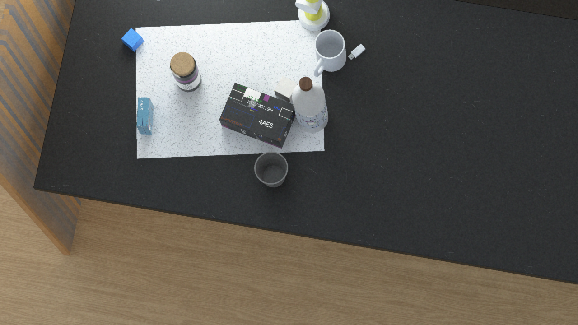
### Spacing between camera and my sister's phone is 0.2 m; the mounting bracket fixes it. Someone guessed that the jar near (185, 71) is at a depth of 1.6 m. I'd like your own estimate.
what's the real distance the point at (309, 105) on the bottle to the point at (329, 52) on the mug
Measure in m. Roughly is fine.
0.3

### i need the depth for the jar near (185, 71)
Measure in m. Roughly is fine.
4.7

